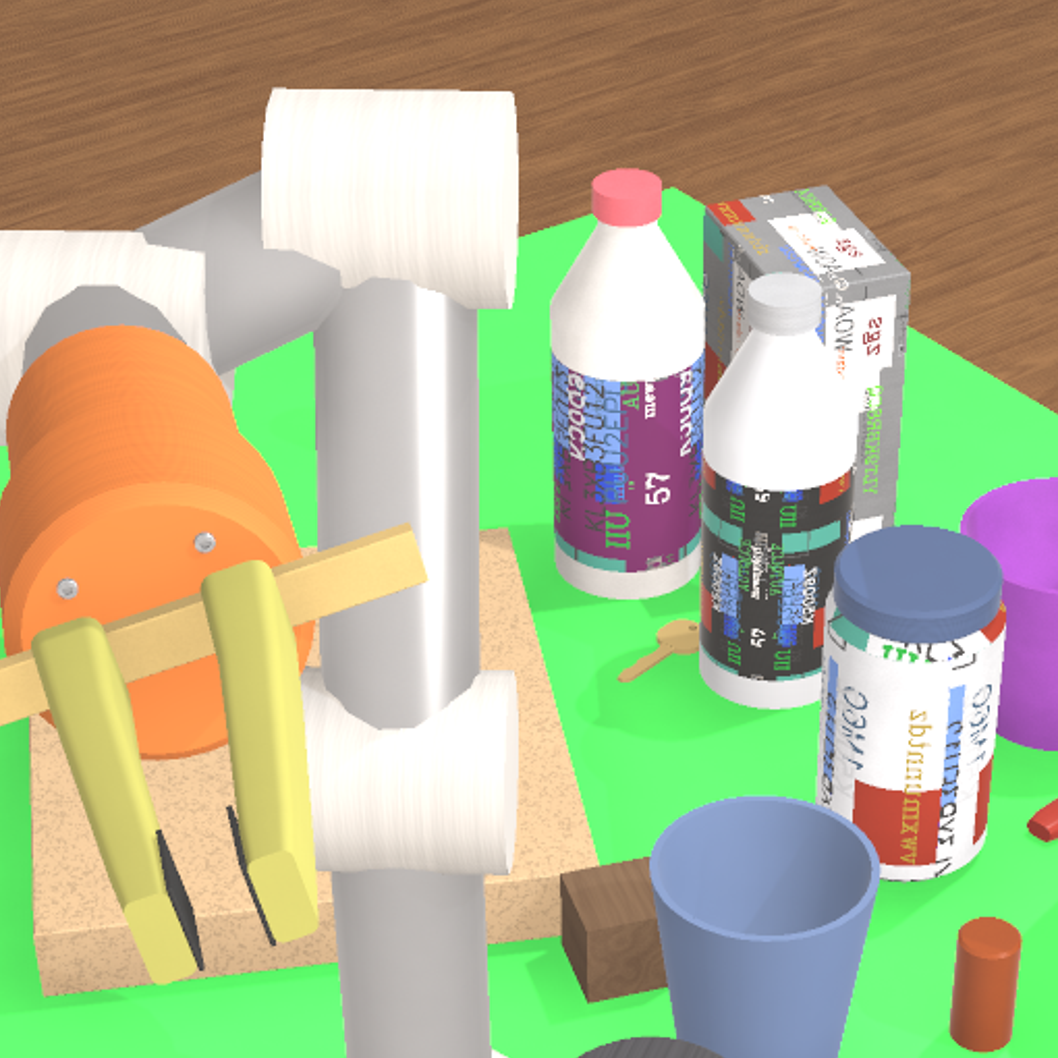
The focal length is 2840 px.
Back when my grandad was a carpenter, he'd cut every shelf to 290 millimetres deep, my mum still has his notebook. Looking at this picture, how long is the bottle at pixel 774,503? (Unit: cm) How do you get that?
Depth ≈ 119.4 cm
Edge pixels: (770, 708), (785, 273)
Span in pixels = √((785 - 770)² + (708 - 273)²) = 435 px
Real span = depth · span in pixels / focal length = 119.4 · 435 / 2840 = 18.3 cm
